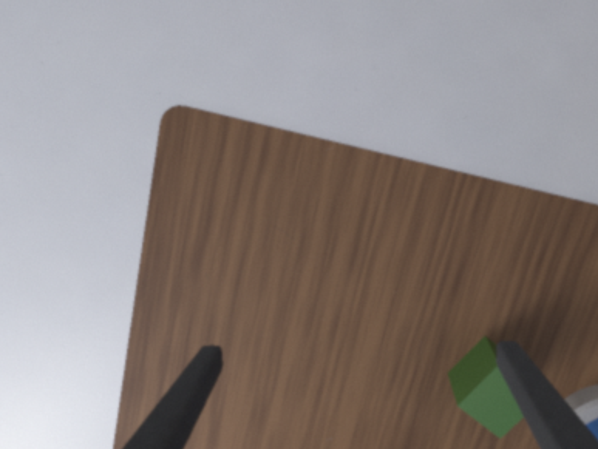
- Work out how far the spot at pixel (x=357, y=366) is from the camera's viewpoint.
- 437 mm, roughly.
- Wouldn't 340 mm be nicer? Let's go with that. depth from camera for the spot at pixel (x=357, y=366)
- I'd say 437 mm.
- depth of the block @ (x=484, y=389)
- I'd estimate 384 mm.
